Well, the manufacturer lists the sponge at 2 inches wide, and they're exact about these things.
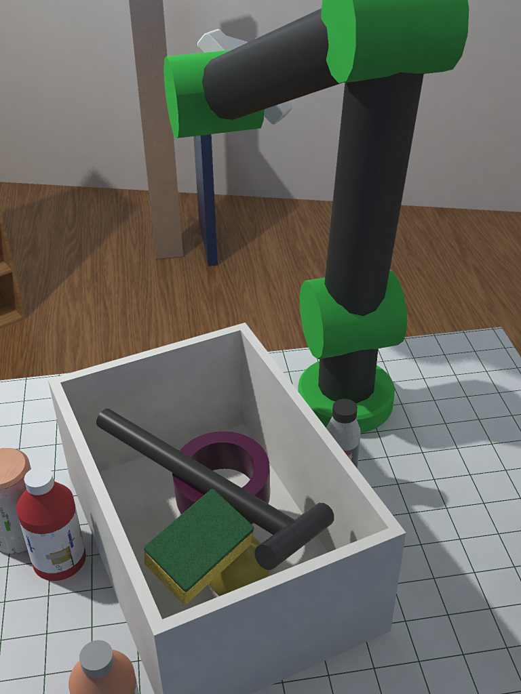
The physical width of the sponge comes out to 2 inches.
